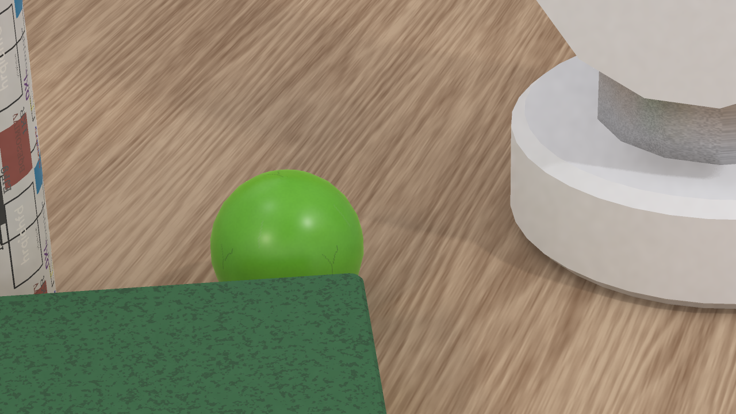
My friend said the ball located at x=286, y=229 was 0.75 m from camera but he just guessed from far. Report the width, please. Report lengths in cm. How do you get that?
Distance: about 54.8 cm
Opposite edges: (213, 227), (358, 220)
Size in the image = sqrt((358 - 213)^2 + (227 - 220)^2) = 145 px
Focal length: about 1980 px
True size = distance * size in the image / focal length = 54.8 * 145 / 1980 = 4.0 cm
